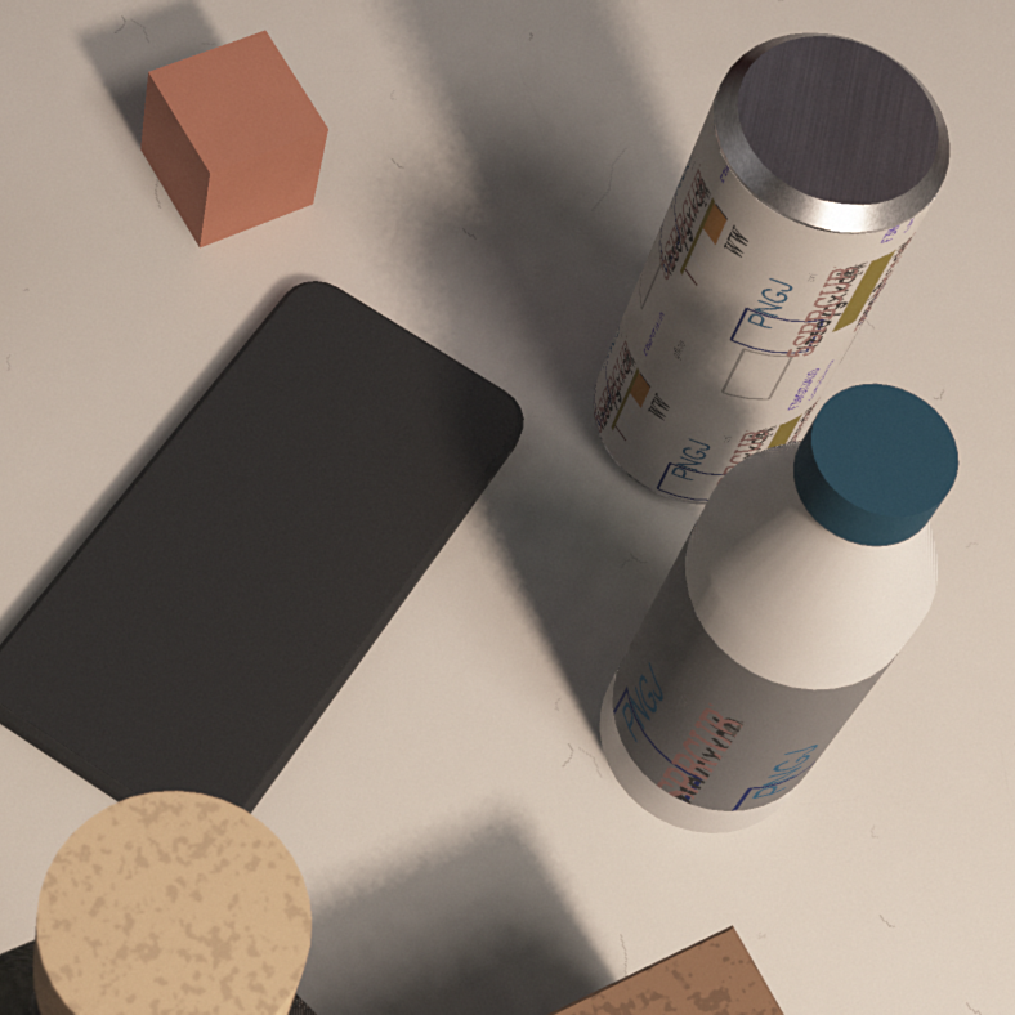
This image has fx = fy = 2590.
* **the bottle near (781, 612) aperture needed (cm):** 5
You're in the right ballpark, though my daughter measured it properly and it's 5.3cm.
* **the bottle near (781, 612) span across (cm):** 5.3
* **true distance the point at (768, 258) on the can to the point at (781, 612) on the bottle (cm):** 8.9
